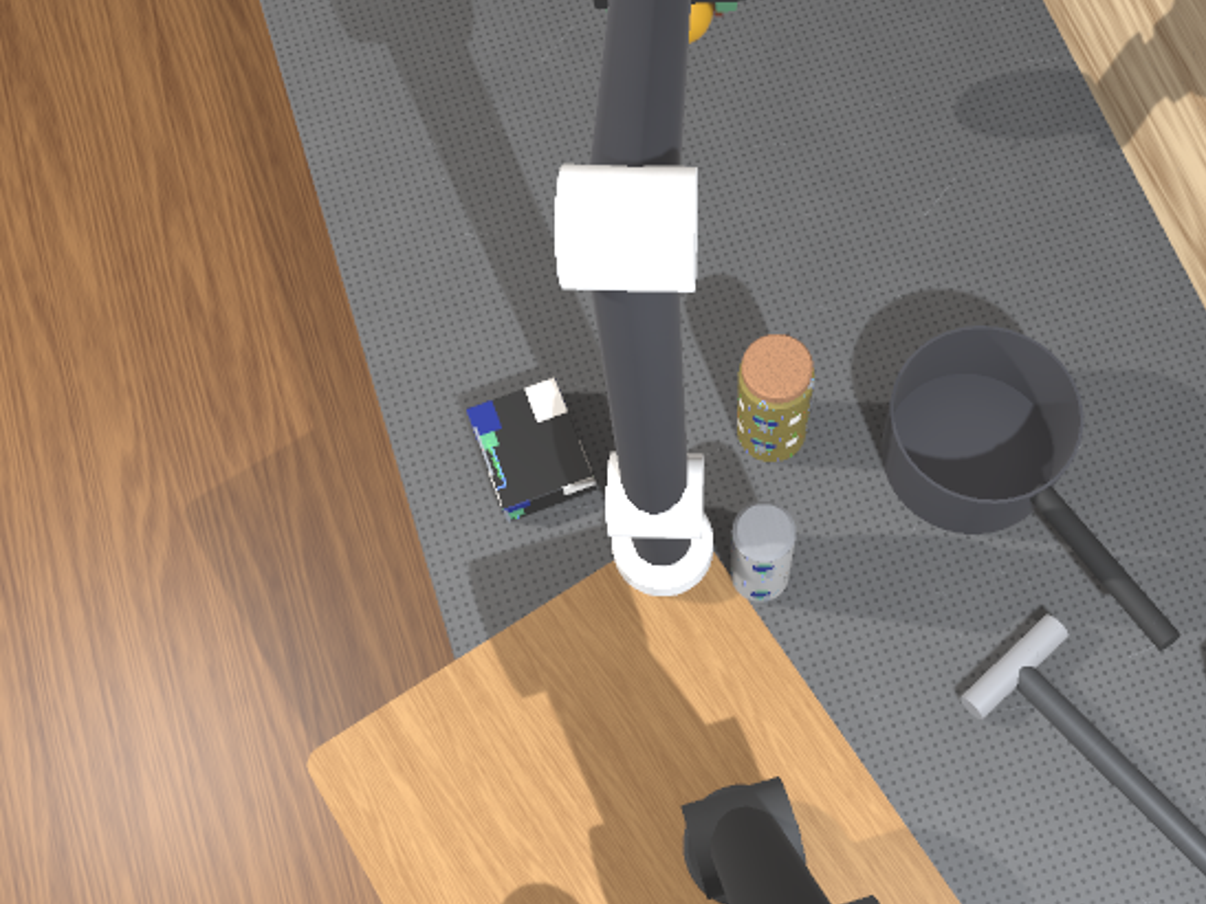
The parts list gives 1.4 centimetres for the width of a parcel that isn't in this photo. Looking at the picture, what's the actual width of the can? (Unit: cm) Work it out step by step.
Depth ≈ 112.8 cm
Endpoints: (731, 549), (790, 554)
Apparent size = √((790 − 731)² + (554 − 549)²) = 59 px
Focal length ≈ 1370 px
True size = depth × apparent size / focal length = 112.8 × 59 / 1370 = 4.9 cm
